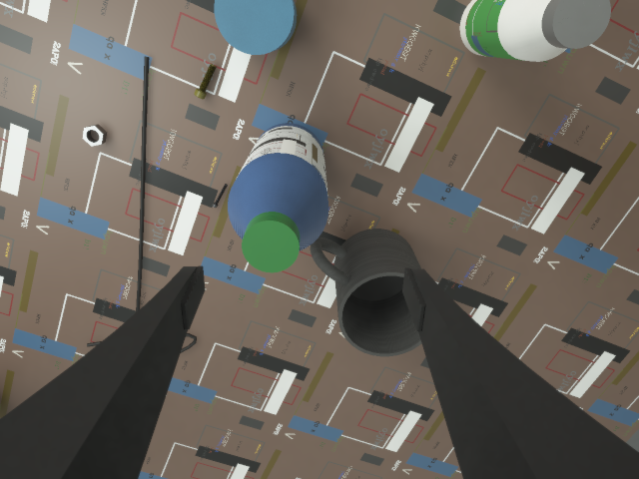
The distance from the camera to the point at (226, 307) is 47 centimetres.
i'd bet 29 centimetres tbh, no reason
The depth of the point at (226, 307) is 47 centimetres.
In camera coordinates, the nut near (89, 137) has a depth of 40 centimetres.
